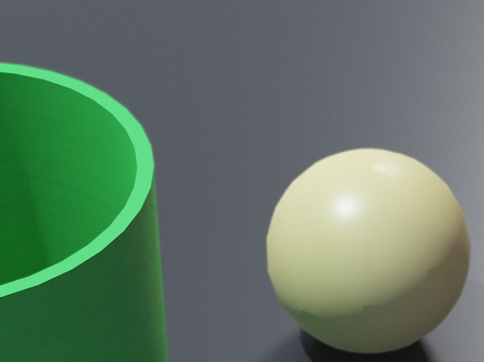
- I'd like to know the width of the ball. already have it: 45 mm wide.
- 45 mm.
